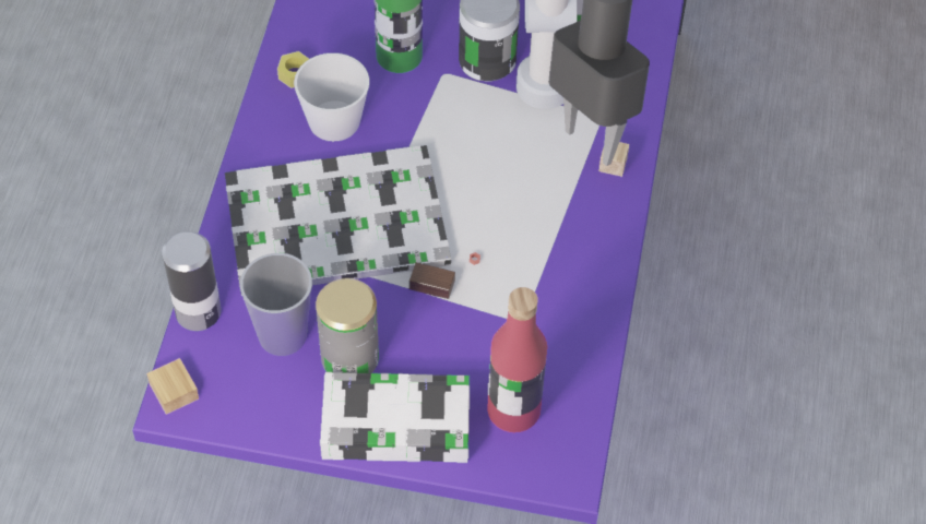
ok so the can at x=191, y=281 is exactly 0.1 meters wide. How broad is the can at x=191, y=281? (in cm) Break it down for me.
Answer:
True span ≈ 10.0 cm, as given
Answer: 10.0 cm
